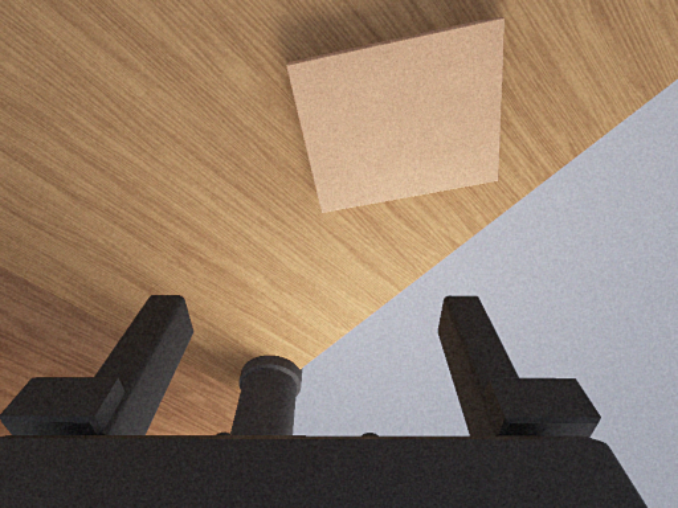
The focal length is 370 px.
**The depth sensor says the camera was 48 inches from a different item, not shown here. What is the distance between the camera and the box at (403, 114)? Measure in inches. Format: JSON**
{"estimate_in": 13.2}

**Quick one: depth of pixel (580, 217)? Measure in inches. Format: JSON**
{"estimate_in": 49.3}

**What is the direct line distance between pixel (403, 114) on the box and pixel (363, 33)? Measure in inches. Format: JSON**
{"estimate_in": 3}

